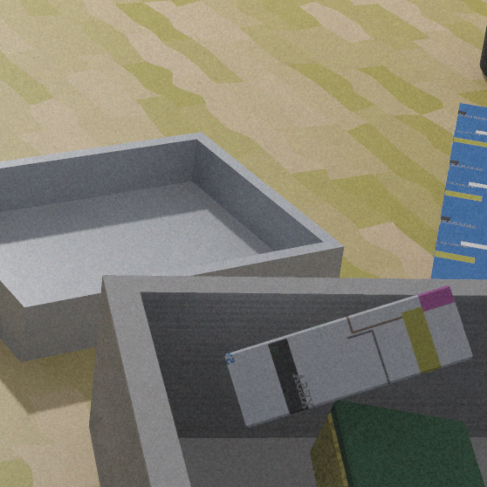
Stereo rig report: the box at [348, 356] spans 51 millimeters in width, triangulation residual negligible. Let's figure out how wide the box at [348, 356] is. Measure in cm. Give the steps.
Physical size = 5.1 cm, as given
Answer: 5.1 cm
